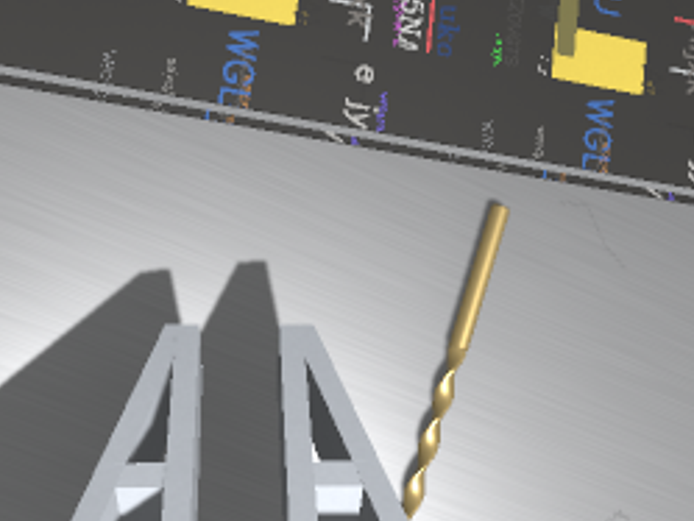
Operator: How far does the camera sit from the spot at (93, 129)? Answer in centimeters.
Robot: 15.1
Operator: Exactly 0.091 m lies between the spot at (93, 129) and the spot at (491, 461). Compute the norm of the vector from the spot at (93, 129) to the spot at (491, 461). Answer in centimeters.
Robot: 9.1
